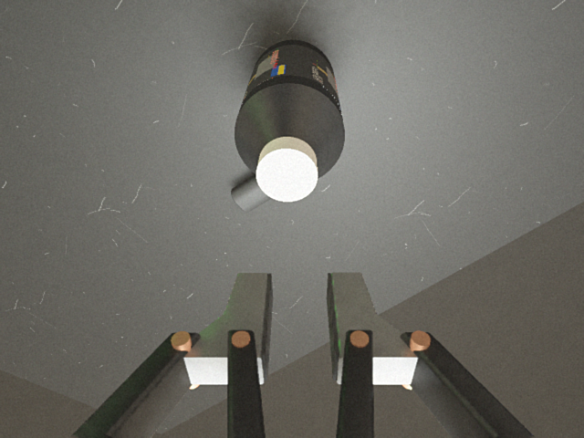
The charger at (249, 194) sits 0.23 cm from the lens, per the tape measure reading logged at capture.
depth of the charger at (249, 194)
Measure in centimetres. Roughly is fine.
That 0.23 cm doesn't fit this picture. I'd estimate 34 cm.
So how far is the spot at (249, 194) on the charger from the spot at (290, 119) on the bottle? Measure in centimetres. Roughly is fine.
approx. 15 cm
